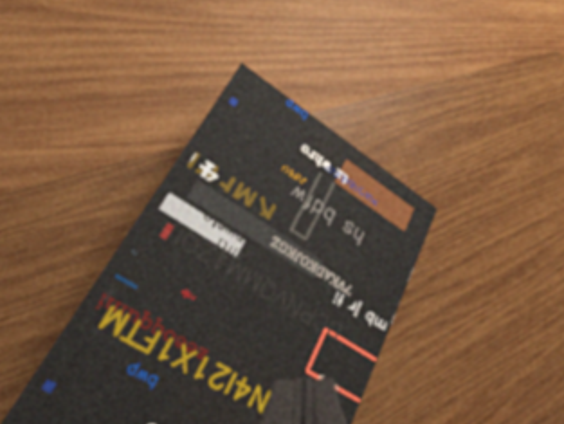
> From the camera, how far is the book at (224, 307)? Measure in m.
Its depth is about 0.203 metres.
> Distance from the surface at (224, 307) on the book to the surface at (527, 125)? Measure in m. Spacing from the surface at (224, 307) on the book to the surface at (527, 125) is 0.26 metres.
From what you told me, 0.26 metres.
